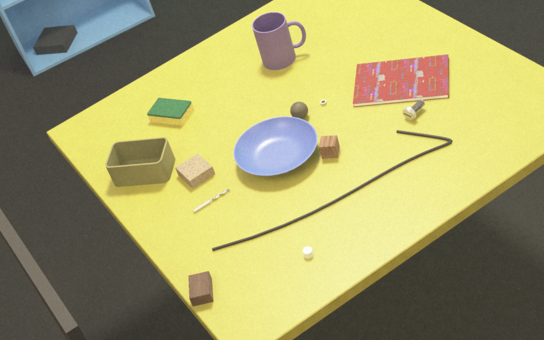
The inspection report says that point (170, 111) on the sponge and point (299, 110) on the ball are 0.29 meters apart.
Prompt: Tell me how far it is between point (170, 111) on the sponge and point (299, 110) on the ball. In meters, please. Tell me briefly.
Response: From what you told me, 0.29 meters.

